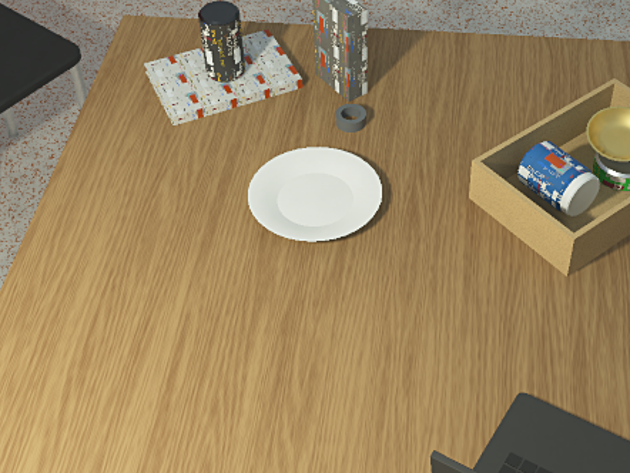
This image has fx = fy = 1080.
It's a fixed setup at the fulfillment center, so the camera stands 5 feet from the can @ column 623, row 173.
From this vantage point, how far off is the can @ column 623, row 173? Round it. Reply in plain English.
Along the camera's viewing axis, the can @ column 623, row 173 is 5 feet out.
